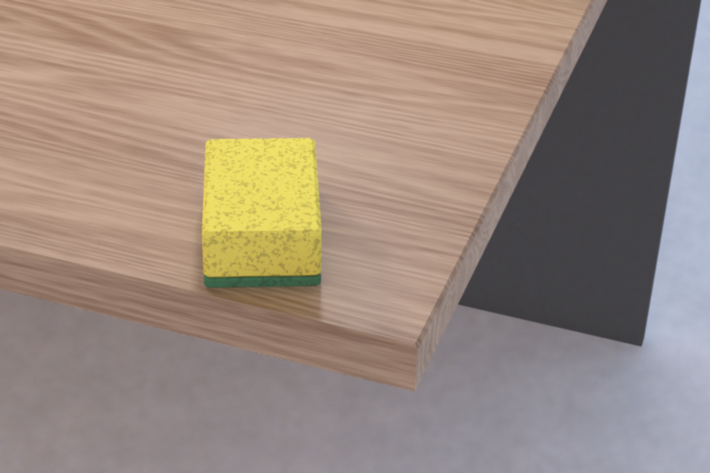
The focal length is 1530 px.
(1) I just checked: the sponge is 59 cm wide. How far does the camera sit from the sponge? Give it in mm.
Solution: 768 mm.
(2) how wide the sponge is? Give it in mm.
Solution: About 59 mm, going by the photo. Is 59 cm a typo?
